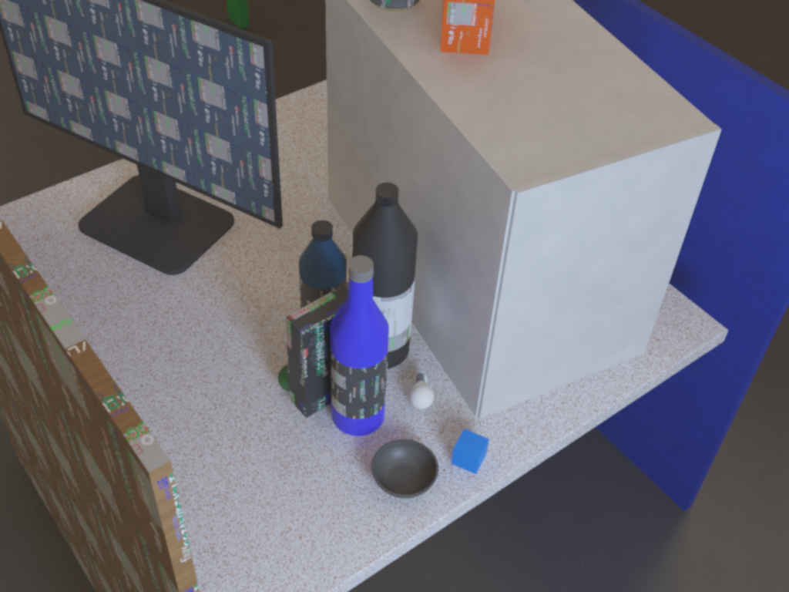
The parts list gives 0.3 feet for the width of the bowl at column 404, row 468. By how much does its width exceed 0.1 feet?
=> 0.2 feet
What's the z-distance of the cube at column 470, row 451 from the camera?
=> 4.4 feet
